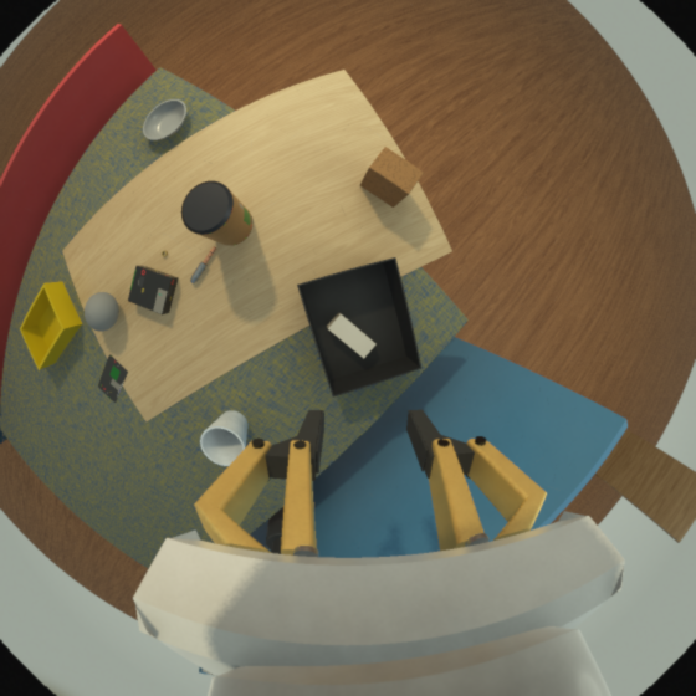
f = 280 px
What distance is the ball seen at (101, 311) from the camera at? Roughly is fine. 13 in
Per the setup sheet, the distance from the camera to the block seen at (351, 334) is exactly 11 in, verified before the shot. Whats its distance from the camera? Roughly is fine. 11 in
